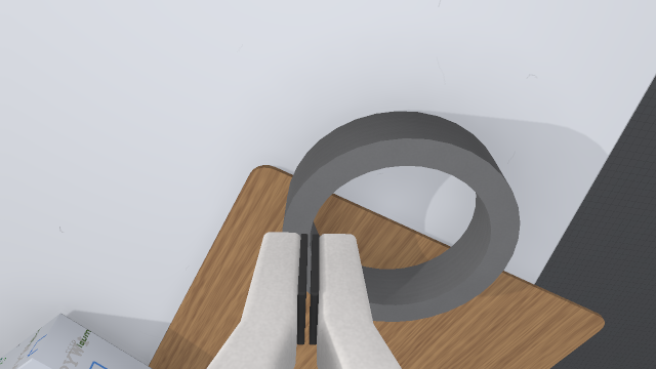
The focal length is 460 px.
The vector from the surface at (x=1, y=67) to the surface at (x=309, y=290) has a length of 15.6 cm.
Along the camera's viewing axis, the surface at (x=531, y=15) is 16.8 cm out.
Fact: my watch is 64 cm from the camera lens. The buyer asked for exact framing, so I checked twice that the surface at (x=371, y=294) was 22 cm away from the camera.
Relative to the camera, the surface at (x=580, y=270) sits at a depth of 128.2 cm.
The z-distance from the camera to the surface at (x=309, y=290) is 21.1 cm.
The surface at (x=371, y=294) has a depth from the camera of 22 cm.
